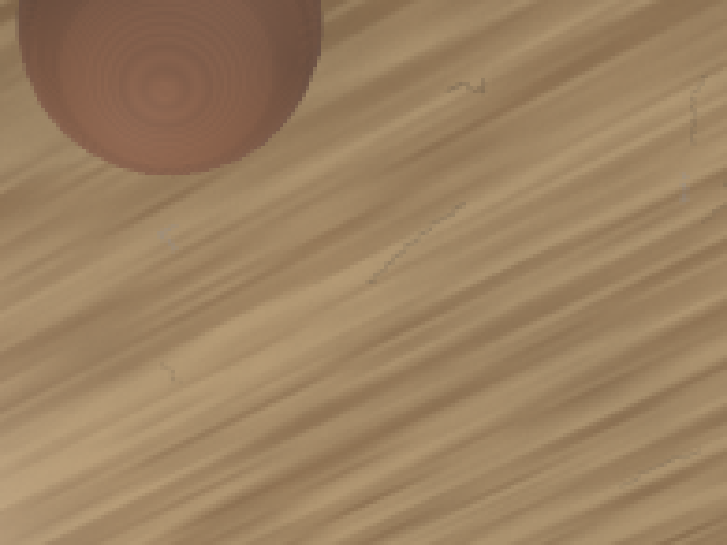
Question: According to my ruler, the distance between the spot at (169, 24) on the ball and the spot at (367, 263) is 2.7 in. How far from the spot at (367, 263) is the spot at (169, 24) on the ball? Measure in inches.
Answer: I'll go with the given 2.7 in.

